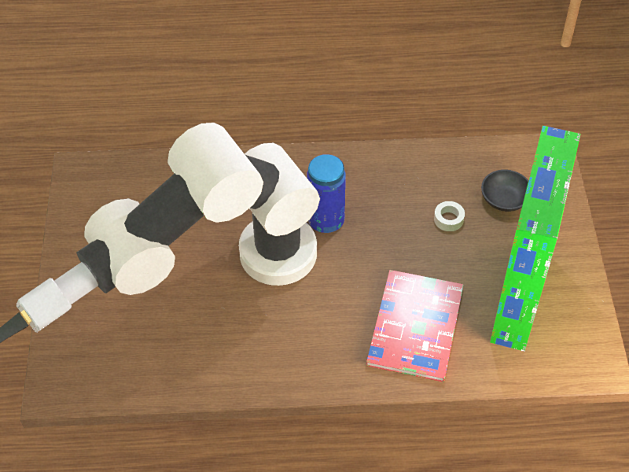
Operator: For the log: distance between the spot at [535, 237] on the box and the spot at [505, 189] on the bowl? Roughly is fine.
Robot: Roughly 0.4m
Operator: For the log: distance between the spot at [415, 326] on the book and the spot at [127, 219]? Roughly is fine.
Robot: Roughly 0.5m
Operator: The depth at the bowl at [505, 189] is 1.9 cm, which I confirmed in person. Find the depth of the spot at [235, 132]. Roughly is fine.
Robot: Roughly 2.9m
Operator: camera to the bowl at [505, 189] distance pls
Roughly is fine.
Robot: I think there's been a mix-up: it looks like 1.9m, not 1.9 cm.
